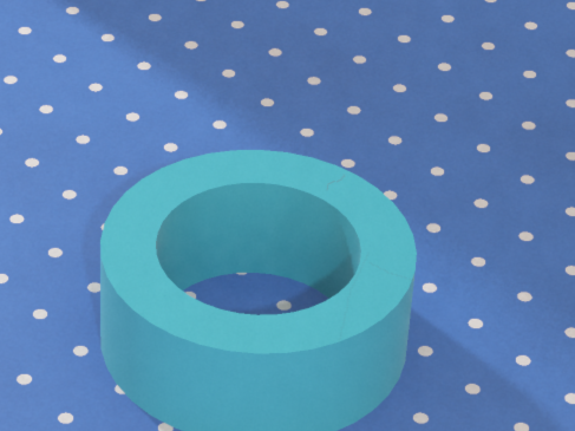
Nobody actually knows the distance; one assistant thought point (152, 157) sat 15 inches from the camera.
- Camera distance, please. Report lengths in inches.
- About 17.2 inches.
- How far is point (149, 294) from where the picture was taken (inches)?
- The camera is 14.9 inches from point (149, 294).
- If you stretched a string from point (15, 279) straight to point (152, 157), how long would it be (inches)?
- Roughly 1.6 inches in a straight line.
